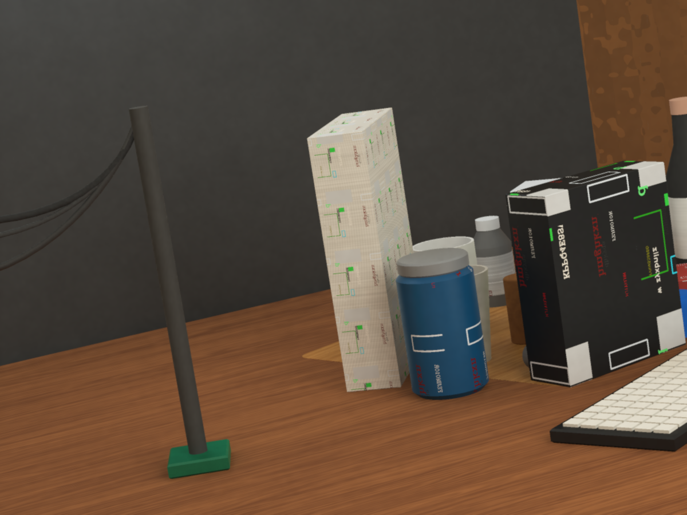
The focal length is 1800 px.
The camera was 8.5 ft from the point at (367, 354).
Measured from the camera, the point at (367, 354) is 8.5 ft away.
